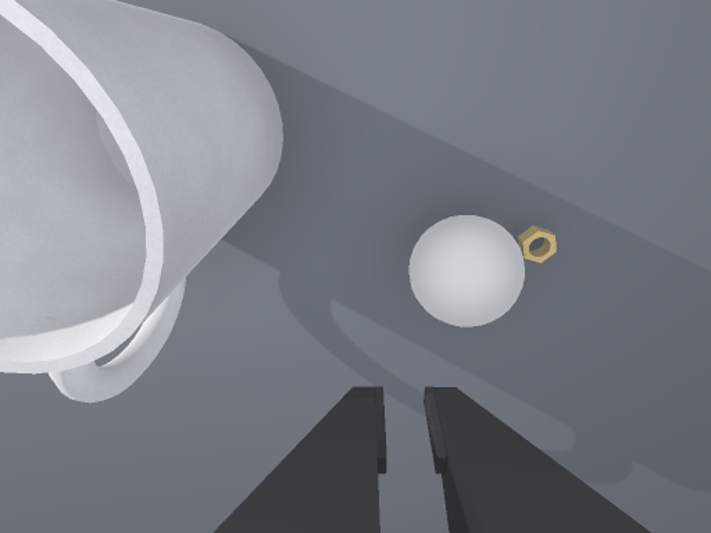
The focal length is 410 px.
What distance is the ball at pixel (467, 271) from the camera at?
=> Its depth is about 5.4 inches.
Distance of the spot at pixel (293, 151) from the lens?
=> Somewhere near 6.4 inches.
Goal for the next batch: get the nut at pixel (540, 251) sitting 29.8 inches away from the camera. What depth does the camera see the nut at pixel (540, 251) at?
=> I'd say 6.8 inches.
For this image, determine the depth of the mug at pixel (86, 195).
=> The depth is 5.7 inches.
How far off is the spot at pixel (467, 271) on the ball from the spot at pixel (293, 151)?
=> It's about 3.2 inches.
